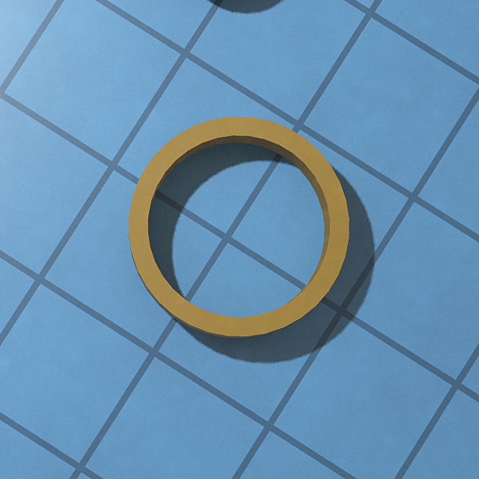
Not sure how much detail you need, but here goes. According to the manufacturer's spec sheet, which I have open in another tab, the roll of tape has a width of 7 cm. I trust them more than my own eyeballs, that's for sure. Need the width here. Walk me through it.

True size ≈ 7.0 cm (from the question)
Answer: 7.0 cm
